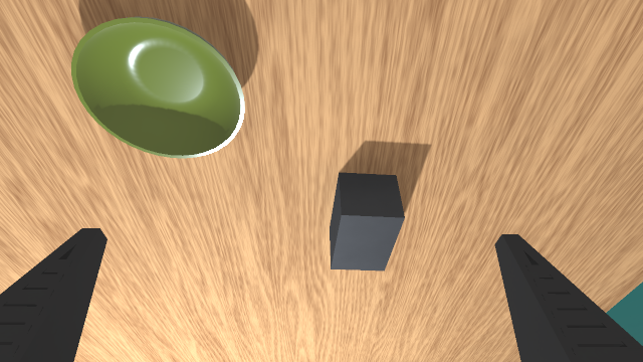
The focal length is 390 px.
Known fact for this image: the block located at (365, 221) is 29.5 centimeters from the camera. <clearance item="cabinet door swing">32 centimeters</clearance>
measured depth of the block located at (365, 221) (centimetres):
29.5
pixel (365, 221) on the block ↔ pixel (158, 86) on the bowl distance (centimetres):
17
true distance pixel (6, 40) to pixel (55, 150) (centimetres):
8.8
